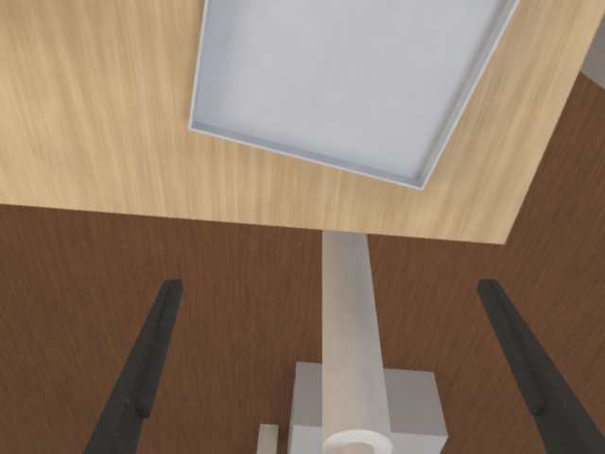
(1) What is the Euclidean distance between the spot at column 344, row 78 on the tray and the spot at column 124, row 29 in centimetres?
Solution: 15.4
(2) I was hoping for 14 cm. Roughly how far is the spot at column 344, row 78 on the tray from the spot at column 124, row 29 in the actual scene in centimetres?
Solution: 15.4
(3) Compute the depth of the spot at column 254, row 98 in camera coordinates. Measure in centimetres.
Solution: 33.6
